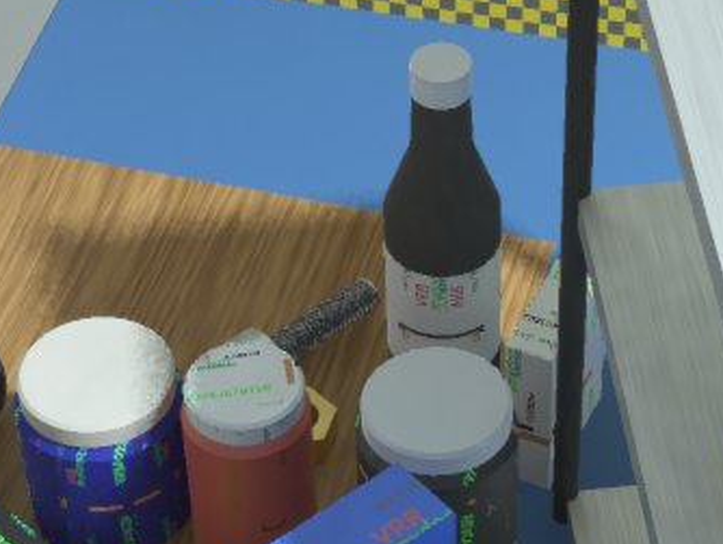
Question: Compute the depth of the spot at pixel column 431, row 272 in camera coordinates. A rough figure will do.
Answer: Around 131 cm

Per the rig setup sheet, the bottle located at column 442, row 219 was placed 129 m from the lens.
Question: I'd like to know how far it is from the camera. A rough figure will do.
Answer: I think there's been a mix-up: it looks like 129 cm, not 129 m.

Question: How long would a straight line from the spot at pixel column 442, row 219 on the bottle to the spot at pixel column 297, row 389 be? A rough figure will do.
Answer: Around 12 cm

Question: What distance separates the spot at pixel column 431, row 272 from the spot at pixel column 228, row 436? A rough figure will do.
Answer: Around 14 cm

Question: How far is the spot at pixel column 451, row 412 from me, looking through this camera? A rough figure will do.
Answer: Around 121 cm

